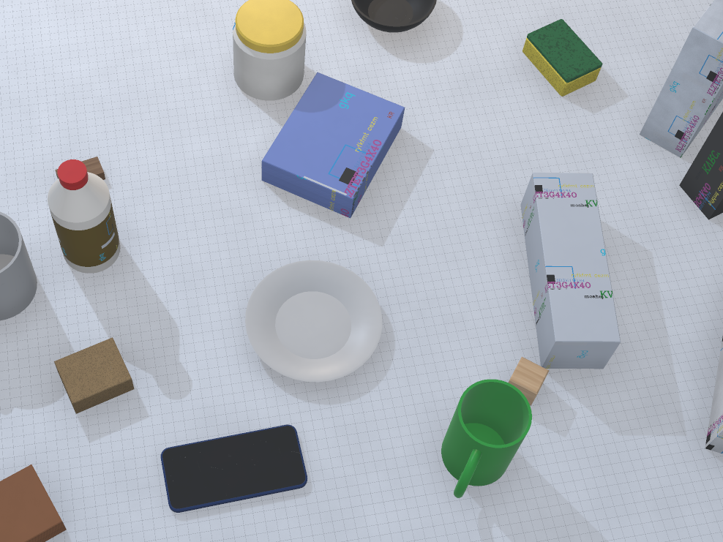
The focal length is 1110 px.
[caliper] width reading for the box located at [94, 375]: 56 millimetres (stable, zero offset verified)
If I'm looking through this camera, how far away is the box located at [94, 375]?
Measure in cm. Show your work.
Real span: about 5.6 cm (your figure)
Endpoints: (65, 387), (124, 362)
Apparent span = sqrt((124 - 65)^2 + (387 - 362)^2) = 64 px
Depth = focal length * real span / apparent span = 1110 * 5.6 / 64 = 97.1 cm
